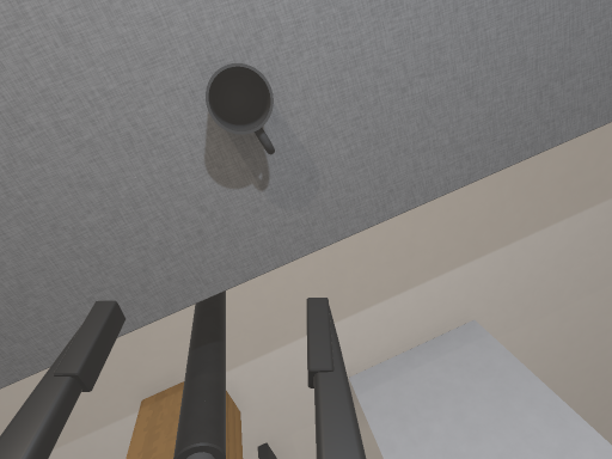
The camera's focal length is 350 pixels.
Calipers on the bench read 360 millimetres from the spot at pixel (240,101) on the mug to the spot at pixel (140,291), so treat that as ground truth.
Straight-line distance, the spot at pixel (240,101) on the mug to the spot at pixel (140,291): 360 millimetres.
